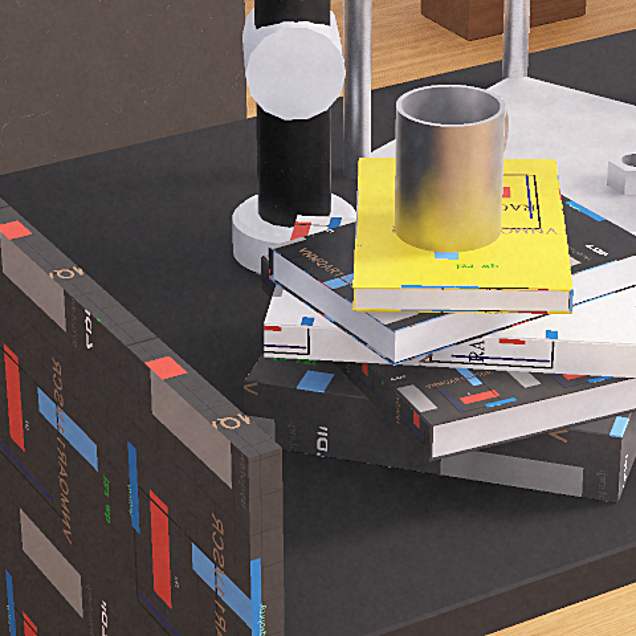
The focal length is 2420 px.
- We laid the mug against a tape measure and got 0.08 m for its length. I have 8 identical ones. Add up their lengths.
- 0.64 m
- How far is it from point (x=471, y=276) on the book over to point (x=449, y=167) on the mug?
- 0.05 m
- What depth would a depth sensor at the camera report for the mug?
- 1.09 m
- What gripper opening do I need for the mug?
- 0.05 m
